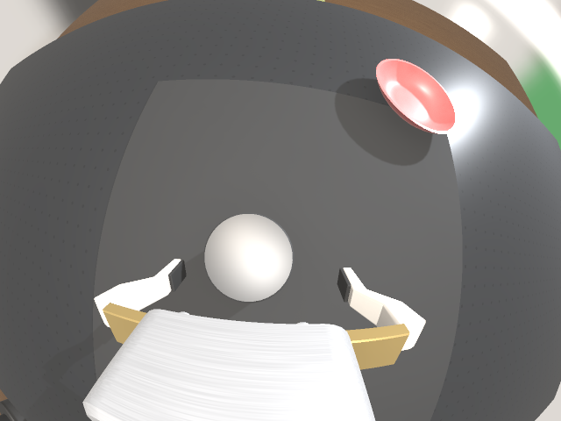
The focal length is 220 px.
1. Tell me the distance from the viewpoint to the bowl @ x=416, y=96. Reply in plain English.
Close to 18.6cm.
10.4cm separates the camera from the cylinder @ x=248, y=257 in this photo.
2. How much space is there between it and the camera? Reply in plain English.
You said it's 10.4cm.
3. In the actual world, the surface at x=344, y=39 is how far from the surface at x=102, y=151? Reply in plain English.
I get 29.6cm.
